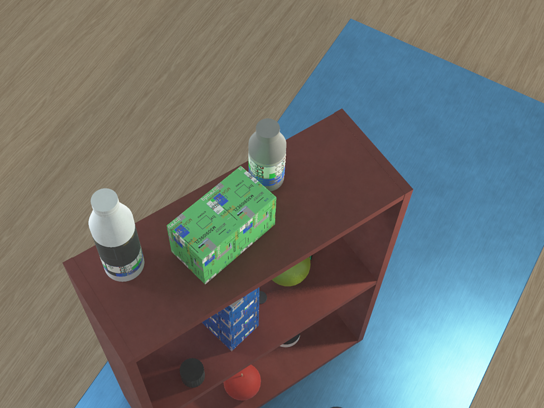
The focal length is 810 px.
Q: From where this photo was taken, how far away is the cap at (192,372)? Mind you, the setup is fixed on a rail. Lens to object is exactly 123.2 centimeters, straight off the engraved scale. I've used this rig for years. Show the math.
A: Distance = 123.2 cm (from the question)
So the depth is 123.2 cm.
